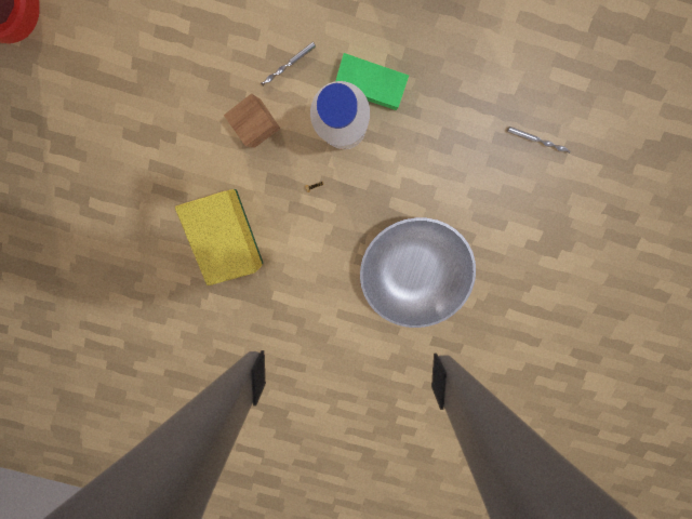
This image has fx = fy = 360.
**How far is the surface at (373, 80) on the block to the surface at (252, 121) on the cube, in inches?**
5.3

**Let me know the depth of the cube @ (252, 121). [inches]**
14.9

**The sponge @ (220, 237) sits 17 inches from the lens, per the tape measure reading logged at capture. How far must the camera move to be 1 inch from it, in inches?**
16

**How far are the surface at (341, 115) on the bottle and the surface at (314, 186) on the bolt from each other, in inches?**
6.8

